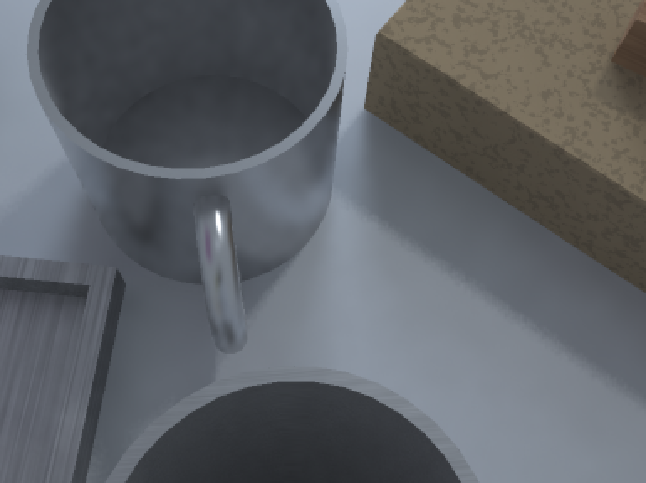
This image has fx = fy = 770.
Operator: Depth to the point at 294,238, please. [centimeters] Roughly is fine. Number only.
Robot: 26
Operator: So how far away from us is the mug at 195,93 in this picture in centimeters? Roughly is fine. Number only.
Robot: 30
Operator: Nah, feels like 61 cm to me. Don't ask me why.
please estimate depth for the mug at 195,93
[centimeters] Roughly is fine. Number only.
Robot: 30
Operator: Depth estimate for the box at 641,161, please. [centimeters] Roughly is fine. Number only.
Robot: 24
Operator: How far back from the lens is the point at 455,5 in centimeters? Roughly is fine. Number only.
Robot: 27
